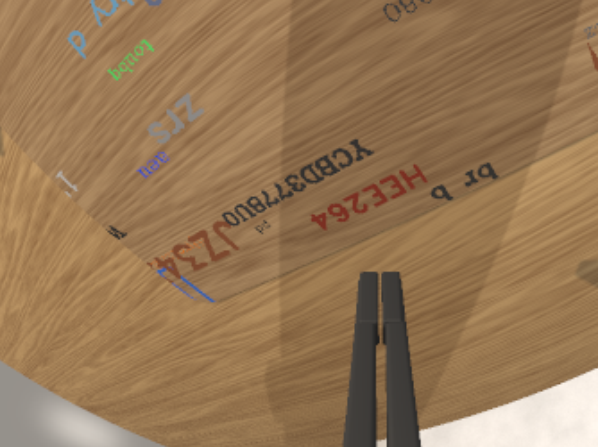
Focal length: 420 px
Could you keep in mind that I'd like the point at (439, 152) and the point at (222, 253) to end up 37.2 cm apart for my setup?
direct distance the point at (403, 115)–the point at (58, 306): 31.8 cm
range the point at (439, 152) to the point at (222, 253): 12.9 cm
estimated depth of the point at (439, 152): 16.9 cm
